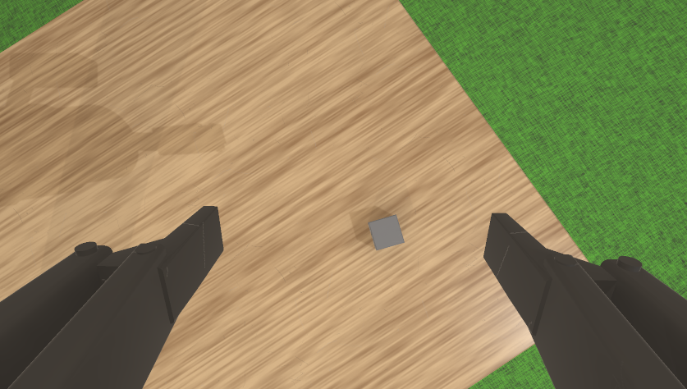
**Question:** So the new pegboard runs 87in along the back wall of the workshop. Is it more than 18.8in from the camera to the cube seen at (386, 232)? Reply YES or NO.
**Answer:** NO

